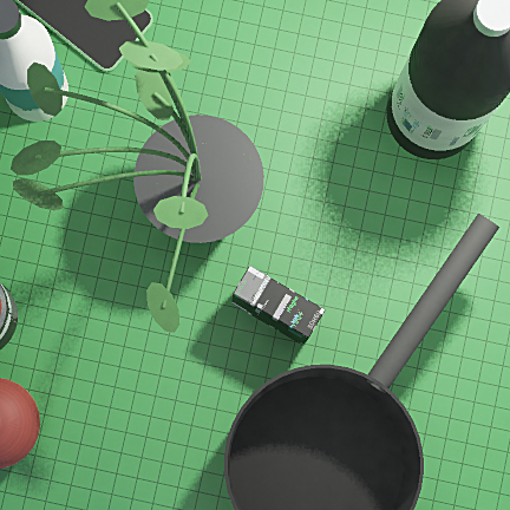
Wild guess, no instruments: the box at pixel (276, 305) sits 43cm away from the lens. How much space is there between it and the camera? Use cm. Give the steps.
Real size ~ 7.6 cm
Opposite edges: (238, 283), (314, 327)
Apparent size = sqrt((314 - 238)**2 + (327 - 283)**2) = 88 px
Focal length ~ 1420 px
Depth = focal length * real size / apparent size = 1420 * 7.6 / 88 = 122.6 cm
